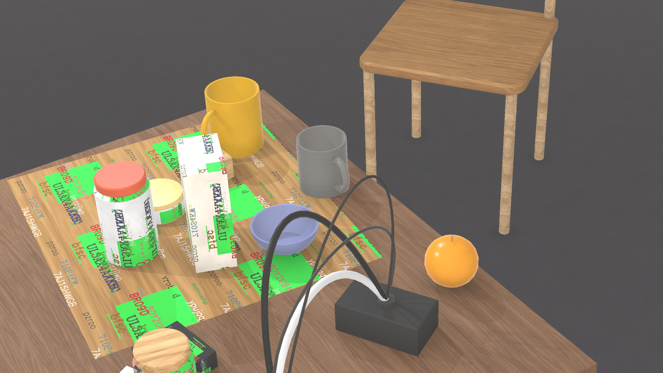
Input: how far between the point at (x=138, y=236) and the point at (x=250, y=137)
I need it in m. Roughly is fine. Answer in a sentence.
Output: A straight line from the point at (x=138, y=236) to the point at (x=250, y=137) would be 0.3 metres long.
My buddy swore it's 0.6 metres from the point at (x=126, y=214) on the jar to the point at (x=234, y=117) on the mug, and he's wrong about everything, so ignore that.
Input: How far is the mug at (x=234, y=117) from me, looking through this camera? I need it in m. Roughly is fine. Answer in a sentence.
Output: The distance between the lens and the mug at (x=234, y=117) is 1.9 metres.
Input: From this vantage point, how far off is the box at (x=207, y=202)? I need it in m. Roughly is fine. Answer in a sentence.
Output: In camera coordinates, the box at (x=207, y=202) has a depth of 1.6 metres.
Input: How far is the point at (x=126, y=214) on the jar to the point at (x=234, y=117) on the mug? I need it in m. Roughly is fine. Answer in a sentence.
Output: The direct distance between the point at (x=126, y=214) on the jar and the point at (x=234, y=117) on the mug works out to 0.3 metres.
